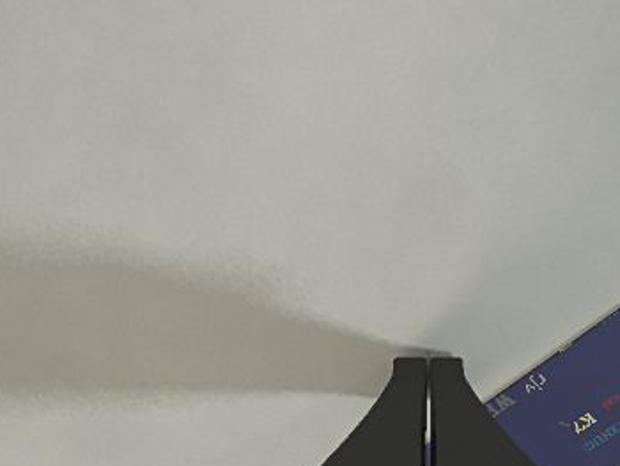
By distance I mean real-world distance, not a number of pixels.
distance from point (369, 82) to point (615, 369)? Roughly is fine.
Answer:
9 centimetres
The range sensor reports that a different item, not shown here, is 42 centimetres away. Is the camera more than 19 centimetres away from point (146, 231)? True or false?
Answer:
false
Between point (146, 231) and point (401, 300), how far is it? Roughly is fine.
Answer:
6 centimetres
